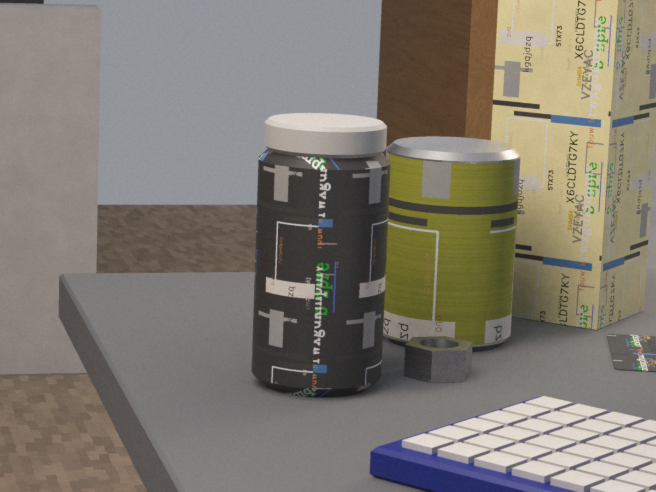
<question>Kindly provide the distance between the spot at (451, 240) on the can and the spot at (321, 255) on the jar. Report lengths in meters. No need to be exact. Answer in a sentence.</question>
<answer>That's roughly 0.13 m.</answer>
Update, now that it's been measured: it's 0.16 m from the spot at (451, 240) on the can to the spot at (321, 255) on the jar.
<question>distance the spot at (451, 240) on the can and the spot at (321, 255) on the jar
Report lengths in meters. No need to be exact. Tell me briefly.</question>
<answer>Straight line: 0.16 m.</answer>
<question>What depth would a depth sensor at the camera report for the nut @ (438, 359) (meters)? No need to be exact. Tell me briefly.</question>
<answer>1.3 m.</answer>
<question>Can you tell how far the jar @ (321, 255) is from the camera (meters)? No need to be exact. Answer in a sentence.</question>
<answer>The camera is 1.24 m from the jar @ (321, 255).</answer>
